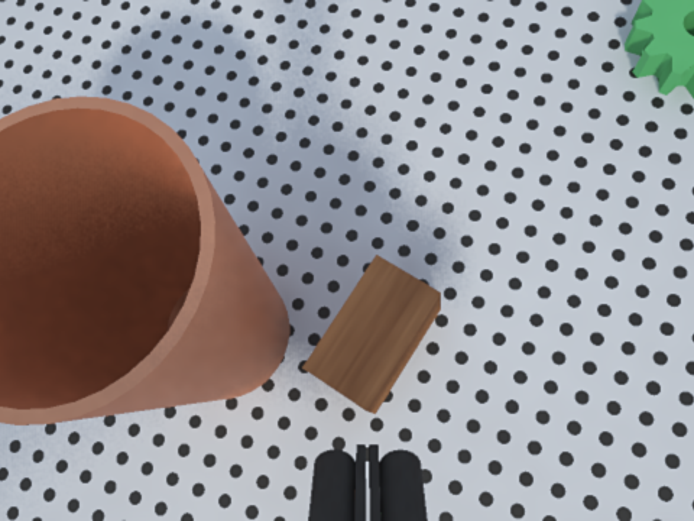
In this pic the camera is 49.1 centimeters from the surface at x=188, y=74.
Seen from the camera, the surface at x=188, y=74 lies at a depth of 49.1 centimeters.
